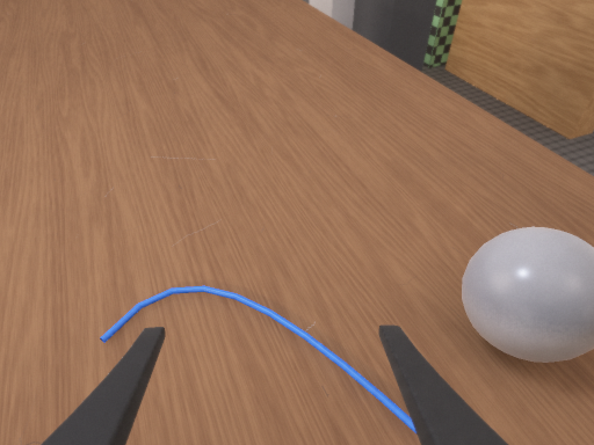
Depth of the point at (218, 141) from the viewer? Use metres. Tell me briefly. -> The depth is 0.396 m.
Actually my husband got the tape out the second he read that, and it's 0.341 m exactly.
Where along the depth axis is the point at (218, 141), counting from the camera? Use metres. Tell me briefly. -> According to the information above, 0.341 m.
